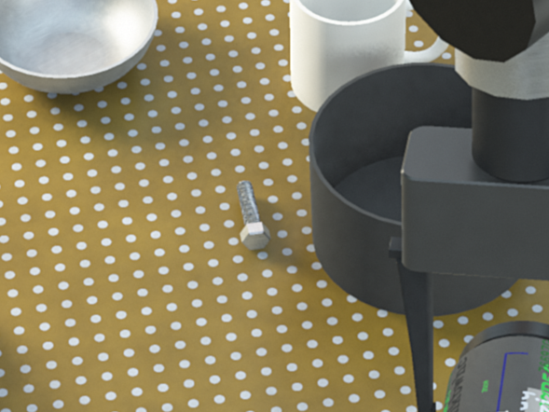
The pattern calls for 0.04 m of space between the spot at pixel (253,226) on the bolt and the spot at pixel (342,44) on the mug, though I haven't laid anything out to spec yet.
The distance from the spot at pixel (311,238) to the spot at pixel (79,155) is 0.2 m.
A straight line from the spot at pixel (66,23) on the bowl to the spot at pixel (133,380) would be 0.38 m long.
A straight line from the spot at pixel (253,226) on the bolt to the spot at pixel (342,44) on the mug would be 0.16 m long.
